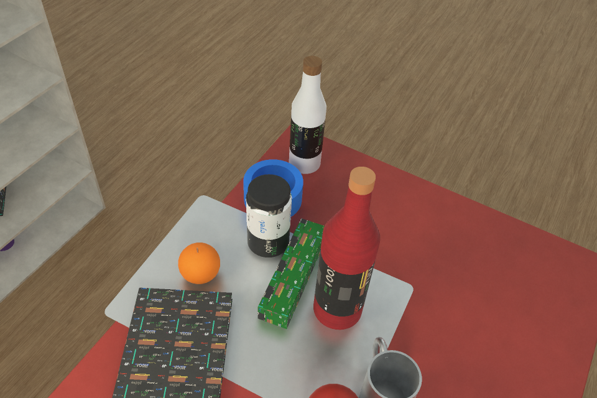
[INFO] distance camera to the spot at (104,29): 288.8cm
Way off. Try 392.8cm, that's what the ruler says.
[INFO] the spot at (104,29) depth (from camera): 392.8cm
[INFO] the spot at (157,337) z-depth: 116.2cm
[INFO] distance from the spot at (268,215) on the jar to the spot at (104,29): 319.8cm
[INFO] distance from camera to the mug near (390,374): 112.4cm
